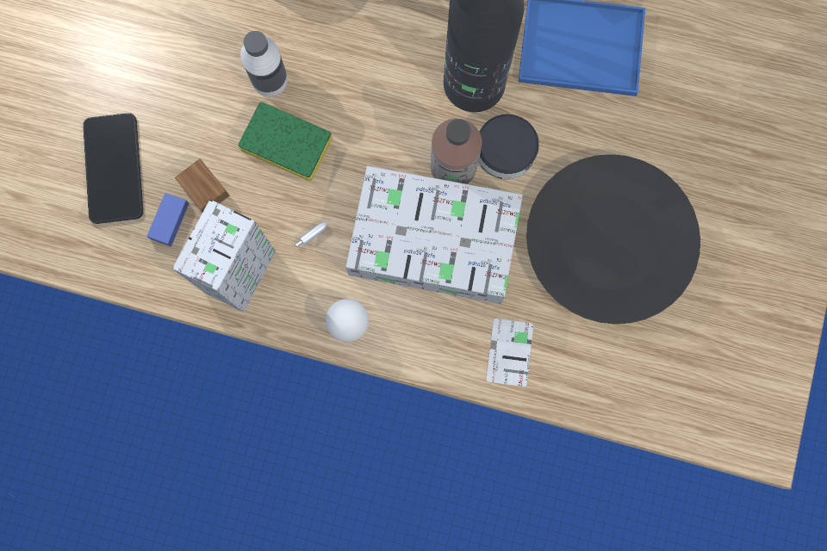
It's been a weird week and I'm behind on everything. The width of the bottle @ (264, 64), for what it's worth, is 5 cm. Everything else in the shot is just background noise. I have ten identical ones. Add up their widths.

50 cm

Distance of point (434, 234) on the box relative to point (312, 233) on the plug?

18 cm

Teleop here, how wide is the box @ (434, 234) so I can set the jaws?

15 cm

